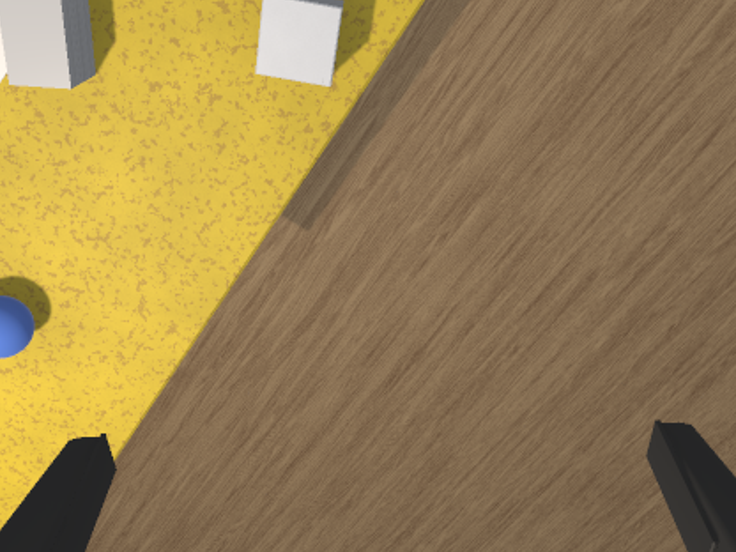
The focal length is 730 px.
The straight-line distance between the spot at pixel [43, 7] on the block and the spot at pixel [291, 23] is 4.8 inches.
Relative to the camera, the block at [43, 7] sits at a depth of 14.4 inches.
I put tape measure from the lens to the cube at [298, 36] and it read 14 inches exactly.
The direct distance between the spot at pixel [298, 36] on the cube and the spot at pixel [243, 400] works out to 45.8 inches.
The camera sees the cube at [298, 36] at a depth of 14 inches.
